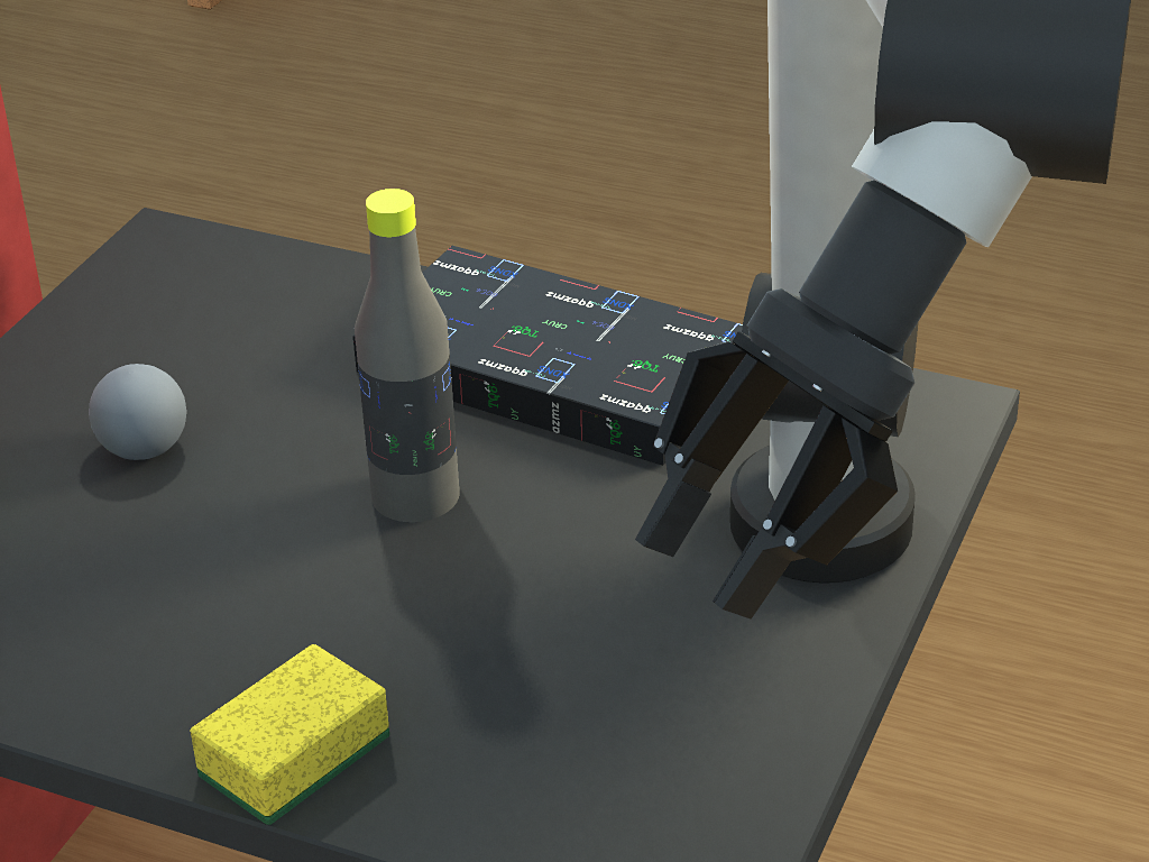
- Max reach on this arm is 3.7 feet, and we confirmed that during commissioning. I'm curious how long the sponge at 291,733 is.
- Around 0.4 feet.
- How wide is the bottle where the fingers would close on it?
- Around 0.2 feet.
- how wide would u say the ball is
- Around 0.2 feet.
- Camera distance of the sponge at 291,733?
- Around 4.3 feet.
